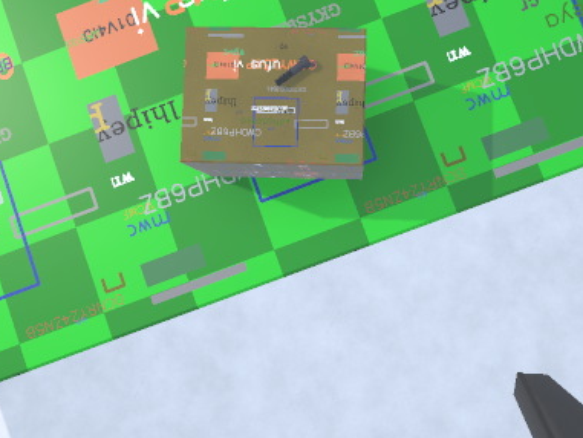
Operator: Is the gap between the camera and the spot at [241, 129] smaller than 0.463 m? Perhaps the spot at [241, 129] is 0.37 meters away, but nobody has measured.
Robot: Yes.
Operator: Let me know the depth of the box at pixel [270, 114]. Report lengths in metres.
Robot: 0.299
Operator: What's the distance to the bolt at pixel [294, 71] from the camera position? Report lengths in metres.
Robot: 0.294
